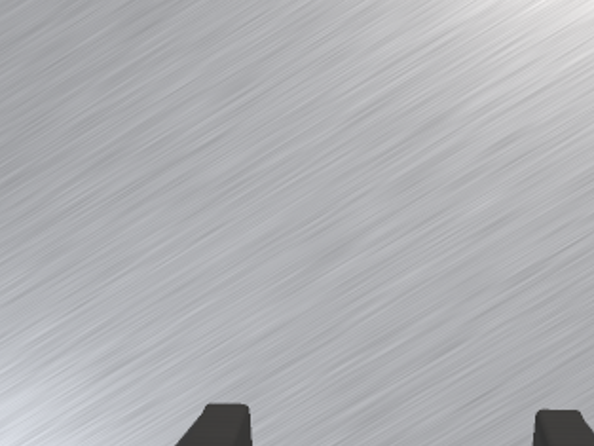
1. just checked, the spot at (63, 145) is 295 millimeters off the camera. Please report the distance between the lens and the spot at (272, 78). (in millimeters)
280 millimeters
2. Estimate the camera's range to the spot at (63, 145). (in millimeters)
295 millimeters
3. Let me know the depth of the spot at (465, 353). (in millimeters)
252 millimeters
